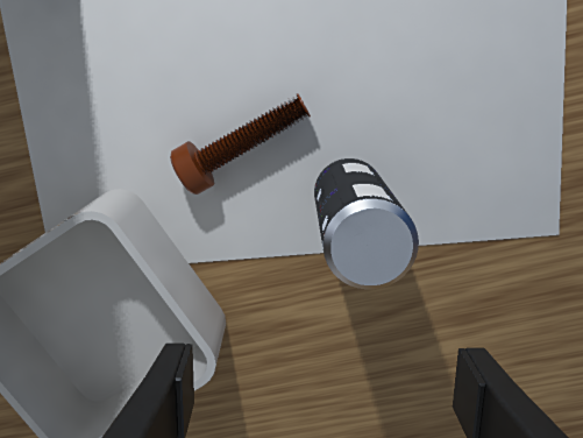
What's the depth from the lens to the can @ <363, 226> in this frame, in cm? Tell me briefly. Maybe 30.5 cm.
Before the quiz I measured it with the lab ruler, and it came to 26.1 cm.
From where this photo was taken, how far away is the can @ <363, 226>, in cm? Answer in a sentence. It's 26.1 cm, as stated.
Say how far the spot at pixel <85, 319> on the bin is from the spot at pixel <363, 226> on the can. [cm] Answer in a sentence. It comes to 23.7 cm.
